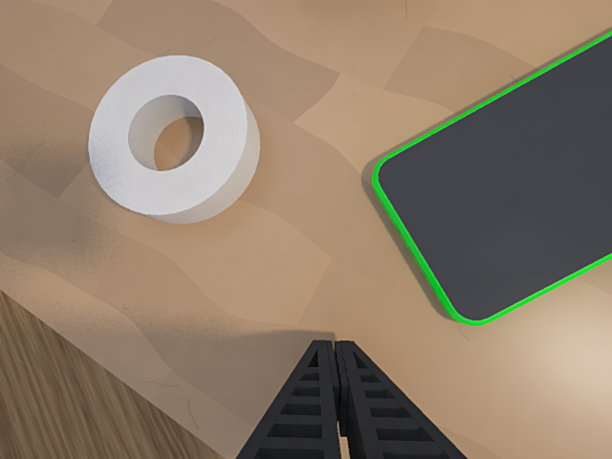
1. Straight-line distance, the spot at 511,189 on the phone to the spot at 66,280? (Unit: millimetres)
185
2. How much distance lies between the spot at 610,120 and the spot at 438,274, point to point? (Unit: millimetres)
84
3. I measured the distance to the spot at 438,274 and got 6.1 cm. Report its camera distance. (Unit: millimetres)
61
